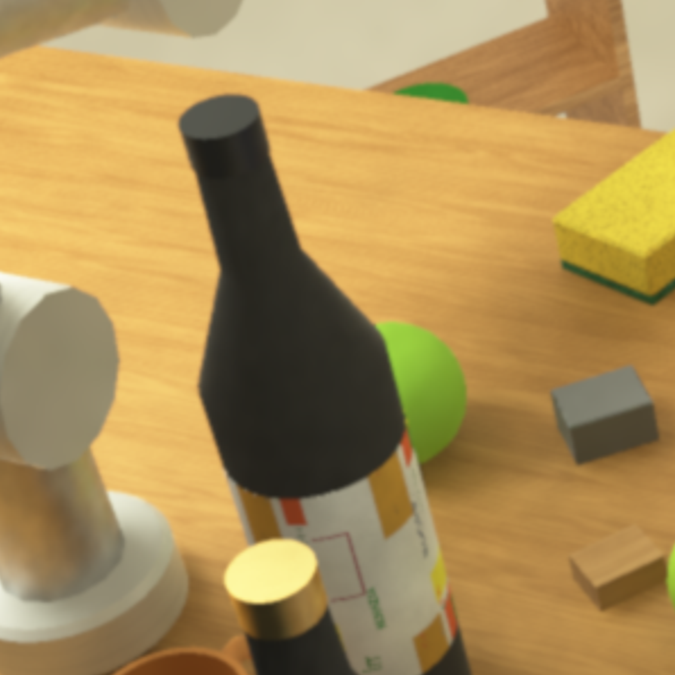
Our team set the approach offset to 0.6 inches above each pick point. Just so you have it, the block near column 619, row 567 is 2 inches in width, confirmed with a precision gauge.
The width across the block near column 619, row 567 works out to 2 inches.
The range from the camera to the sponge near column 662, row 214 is 63.5 inches.
